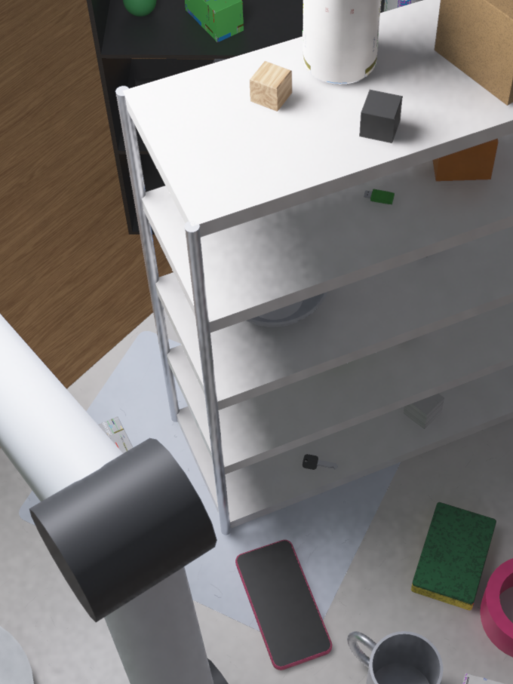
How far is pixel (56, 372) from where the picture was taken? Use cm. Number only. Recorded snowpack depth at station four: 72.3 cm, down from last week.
250.5
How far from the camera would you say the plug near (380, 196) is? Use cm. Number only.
112.6
